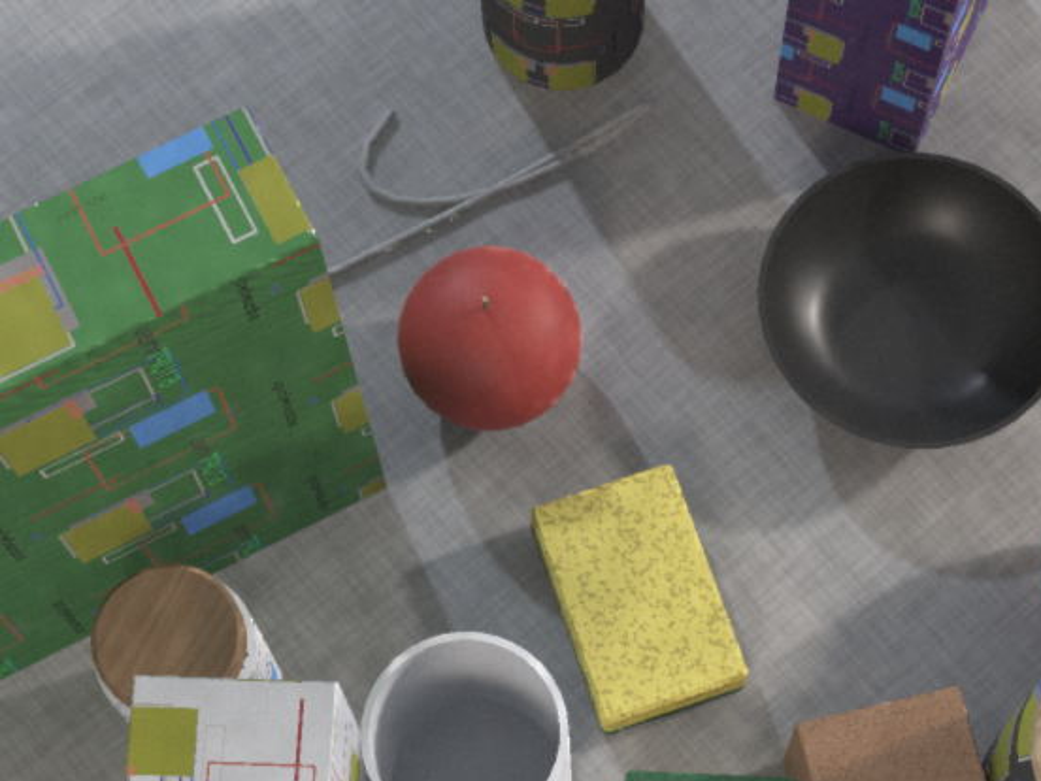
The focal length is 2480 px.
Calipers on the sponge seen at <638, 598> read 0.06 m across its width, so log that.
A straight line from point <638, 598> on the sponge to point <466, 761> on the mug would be 0.09 m long.
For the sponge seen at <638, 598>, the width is 0.06 m.
